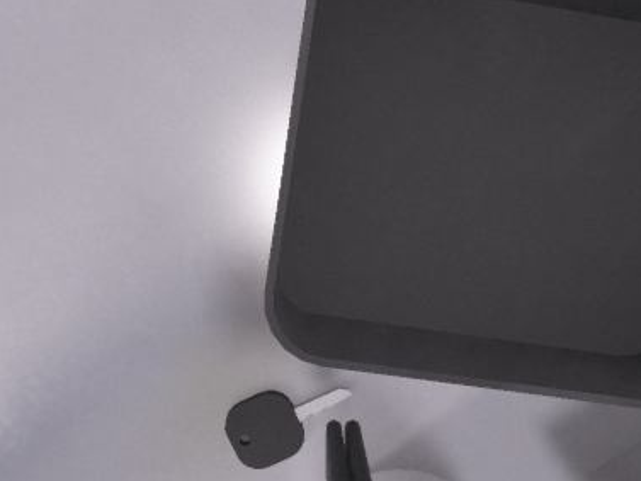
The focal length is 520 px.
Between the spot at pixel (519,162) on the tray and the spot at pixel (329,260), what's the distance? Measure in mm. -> approx. 74 mm
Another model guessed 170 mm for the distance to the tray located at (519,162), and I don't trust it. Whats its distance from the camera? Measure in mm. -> approx. 181 mm
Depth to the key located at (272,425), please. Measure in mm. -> approx. 187 mm
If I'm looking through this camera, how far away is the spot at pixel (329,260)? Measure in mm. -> approx. 181 mm
